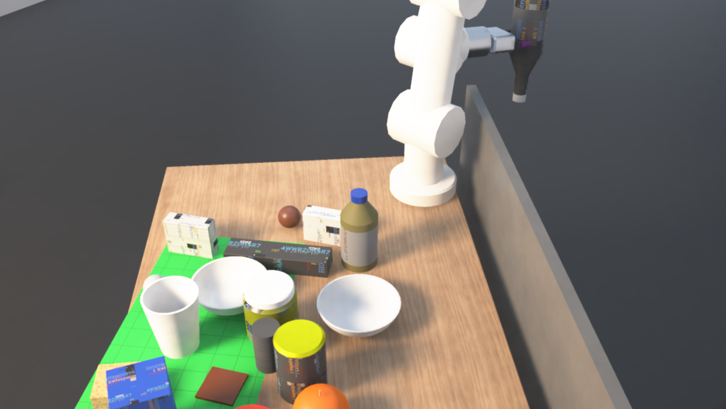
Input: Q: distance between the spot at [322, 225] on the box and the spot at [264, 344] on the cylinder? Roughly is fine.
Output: Straight line: 33 cm.
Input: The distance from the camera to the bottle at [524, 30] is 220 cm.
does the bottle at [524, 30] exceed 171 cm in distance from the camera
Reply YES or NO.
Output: YES
